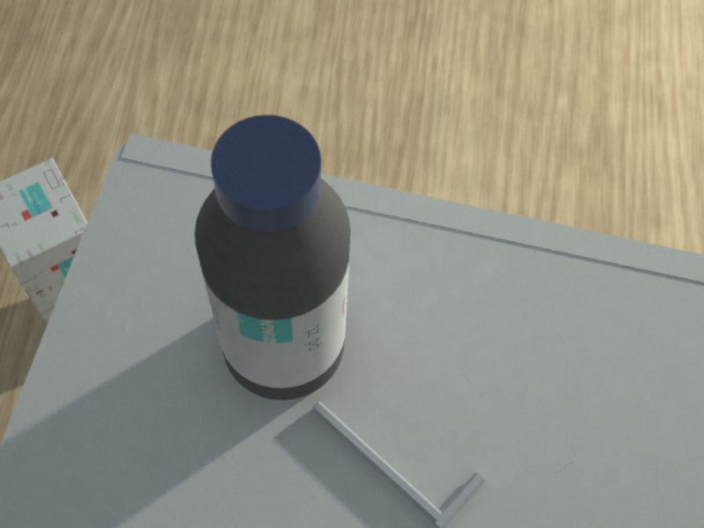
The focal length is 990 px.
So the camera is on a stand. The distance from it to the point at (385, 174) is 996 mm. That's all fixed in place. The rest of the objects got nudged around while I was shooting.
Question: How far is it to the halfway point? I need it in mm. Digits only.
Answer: 498

